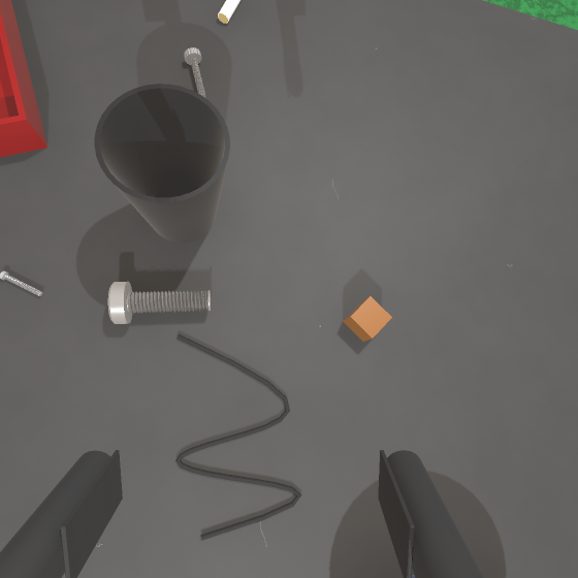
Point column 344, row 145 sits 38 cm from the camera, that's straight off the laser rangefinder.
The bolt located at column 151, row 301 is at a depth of 30.6 cm.
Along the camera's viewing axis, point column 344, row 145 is 38 cm out.
